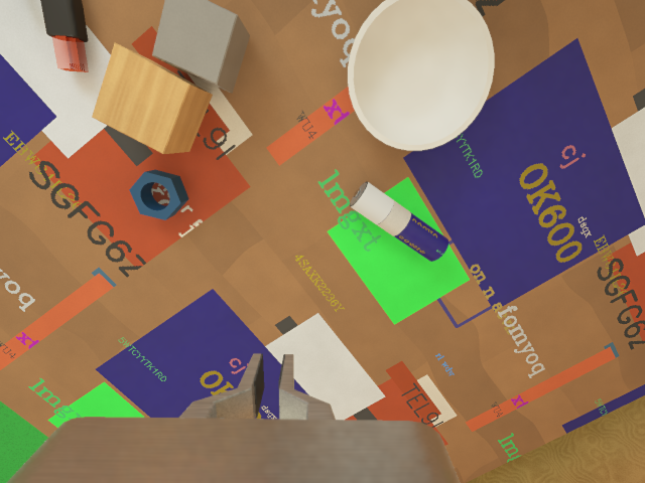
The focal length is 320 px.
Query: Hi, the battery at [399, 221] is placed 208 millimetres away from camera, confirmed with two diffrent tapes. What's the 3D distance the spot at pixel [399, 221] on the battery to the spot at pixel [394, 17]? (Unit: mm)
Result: approx. 117 millimetres
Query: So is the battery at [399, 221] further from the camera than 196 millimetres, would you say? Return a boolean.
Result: true
